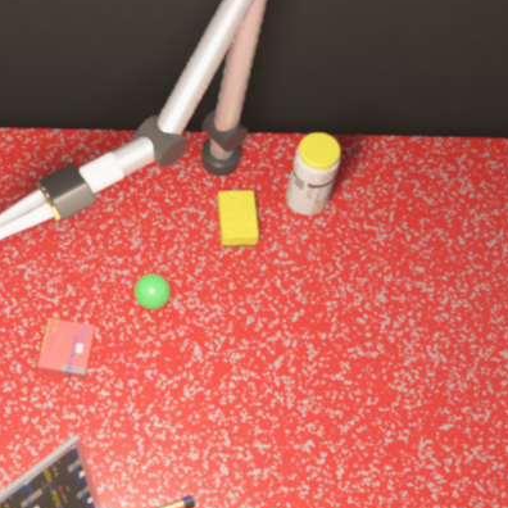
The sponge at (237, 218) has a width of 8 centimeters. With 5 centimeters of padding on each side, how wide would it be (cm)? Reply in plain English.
That comes to 18 centimeters.
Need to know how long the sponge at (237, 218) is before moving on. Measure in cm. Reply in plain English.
The longest visible dimension of the sponge at (237, 218) is 13 centimeters.
